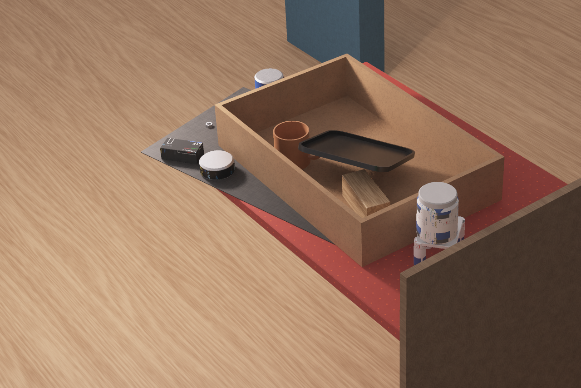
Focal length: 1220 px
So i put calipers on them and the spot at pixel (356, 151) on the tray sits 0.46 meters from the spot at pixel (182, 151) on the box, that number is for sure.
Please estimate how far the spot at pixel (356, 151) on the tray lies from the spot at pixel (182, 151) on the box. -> That's given as 0.46 meters.
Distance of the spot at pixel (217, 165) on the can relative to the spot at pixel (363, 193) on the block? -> It comes to 0.4 meters.
